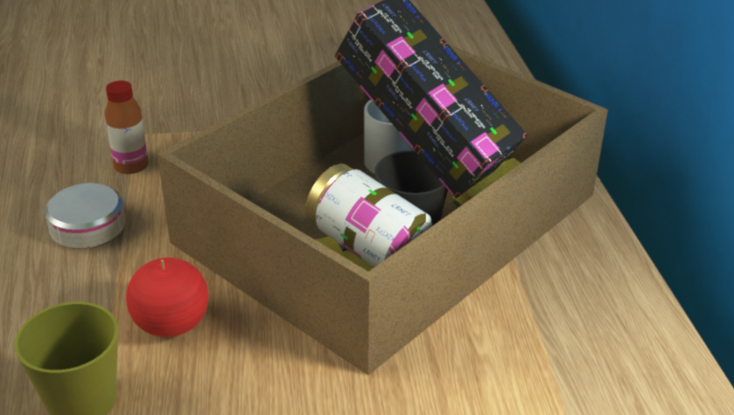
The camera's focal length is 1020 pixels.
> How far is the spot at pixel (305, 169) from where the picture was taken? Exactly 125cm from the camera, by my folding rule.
125cm.
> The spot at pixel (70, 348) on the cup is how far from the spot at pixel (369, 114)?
47cm.
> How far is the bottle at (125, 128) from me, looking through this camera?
121cm.
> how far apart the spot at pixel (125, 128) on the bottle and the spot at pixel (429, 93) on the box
39cm.
